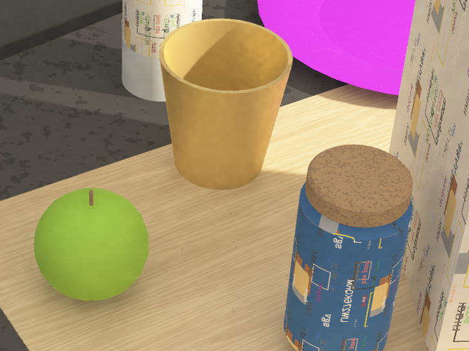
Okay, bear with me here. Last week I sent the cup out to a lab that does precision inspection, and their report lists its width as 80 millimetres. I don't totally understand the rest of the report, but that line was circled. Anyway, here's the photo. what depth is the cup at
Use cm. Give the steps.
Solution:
Real size = 8.0 cm (given)
Edges: (163, 86), (275, 119)
Size in pixels = sqrt((275 - 163)**2 + (119 - 86)**2) = 117 px
Focal length ~ 1260 px
Depth = focal length * real size / size in pixels = 1260 * 8.0 / 117 = 86.2 cm
